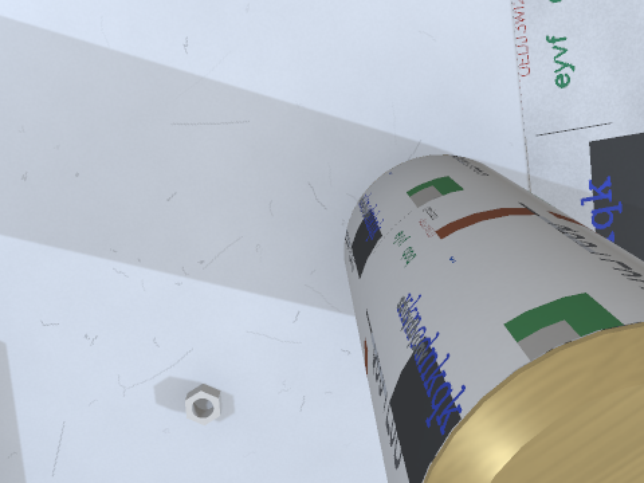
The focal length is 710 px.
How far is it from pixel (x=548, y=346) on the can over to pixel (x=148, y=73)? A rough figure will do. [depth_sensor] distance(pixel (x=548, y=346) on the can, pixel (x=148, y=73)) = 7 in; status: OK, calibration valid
7 in
